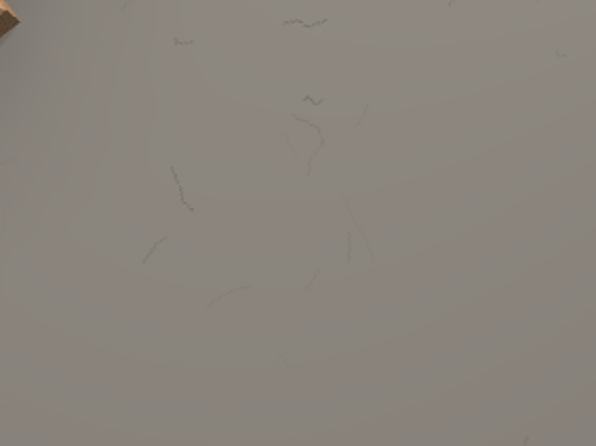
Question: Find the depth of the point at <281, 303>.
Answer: 7.6 inches.

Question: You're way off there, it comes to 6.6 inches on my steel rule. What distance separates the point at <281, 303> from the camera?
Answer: 6.6 inches.

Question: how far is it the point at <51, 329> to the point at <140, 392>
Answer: 0.8 inches.

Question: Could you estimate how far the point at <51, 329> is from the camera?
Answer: 6.3 inches.

